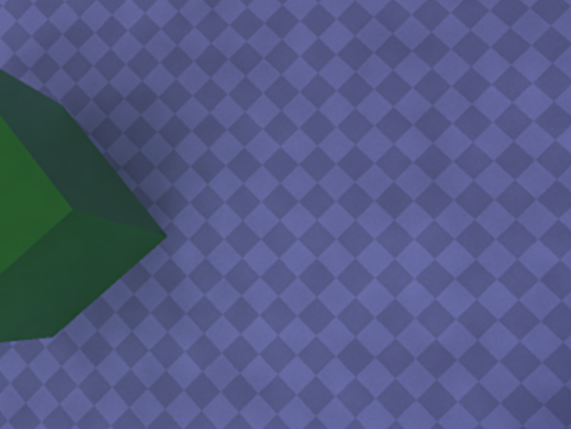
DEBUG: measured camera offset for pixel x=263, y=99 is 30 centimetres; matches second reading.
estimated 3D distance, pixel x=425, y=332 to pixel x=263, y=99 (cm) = 11
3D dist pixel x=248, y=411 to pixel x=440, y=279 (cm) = 9
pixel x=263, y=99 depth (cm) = 30
